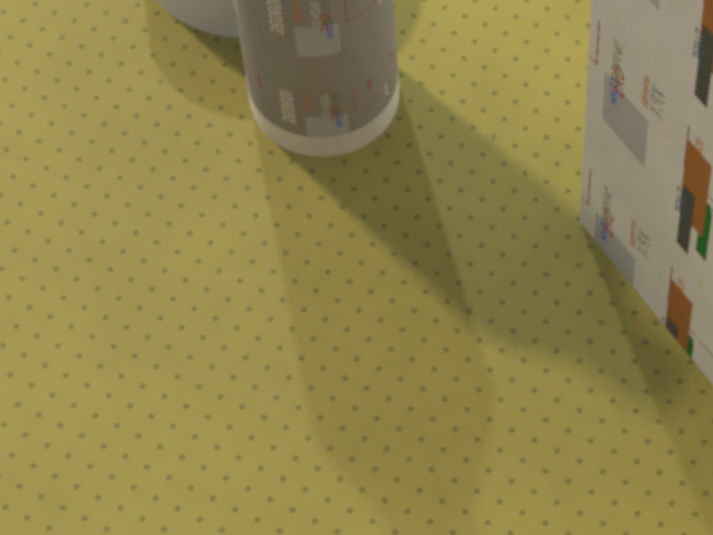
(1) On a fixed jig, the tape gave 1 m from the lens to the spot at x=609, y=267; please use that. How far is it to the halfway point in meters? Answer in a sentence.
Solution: It works out to 0.5 m.
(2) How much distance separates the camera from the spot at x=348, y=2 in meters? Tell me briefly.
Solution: Depth: 0.948 m.
